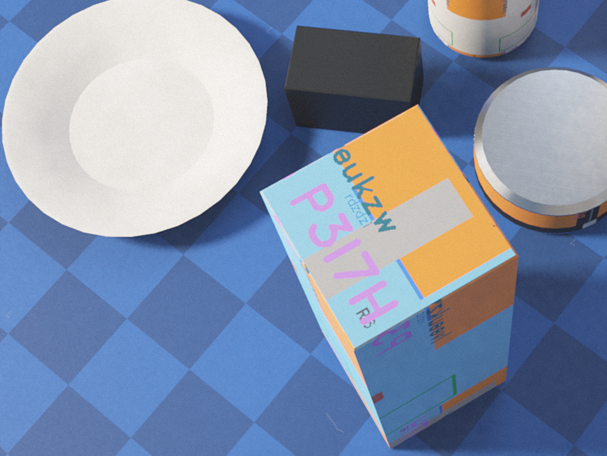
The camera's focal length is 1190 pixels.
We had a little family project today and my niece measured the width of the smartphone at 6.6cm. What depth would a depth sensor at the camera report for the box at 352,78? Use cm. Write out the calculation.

Physical span: about 7.2 cm
Opposite edges: (287, 75), (421, 88)
Span in pixels = sqrt((421 - 287)^2 + (88 - 75)^2) = 135 px
Depth = focal length * physical span / span in pixels = 1190 * 7.2 / 135 = 63.5 cm
